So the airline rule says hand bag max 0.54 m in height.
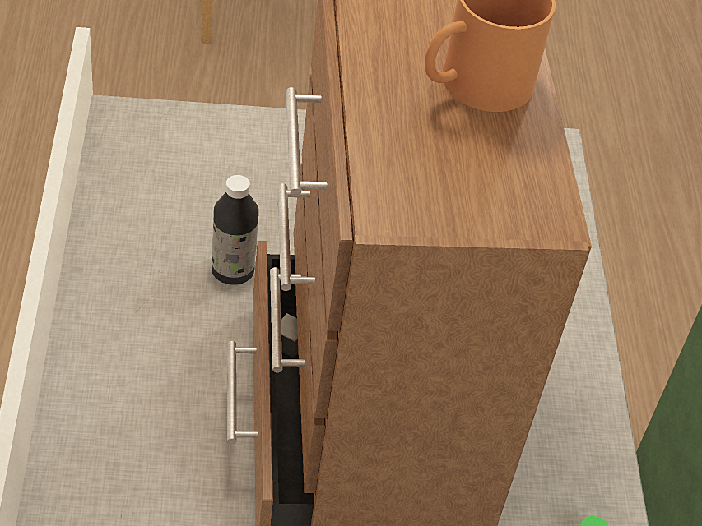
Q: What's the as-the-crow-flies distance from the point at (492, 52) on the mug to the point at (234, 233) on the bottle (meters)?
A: approx. 0.63 m
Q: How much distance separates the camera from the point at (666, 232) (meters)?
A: approx. 3.3 m
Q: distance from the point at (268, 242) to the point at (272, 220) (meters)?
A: approx. 0.04 m
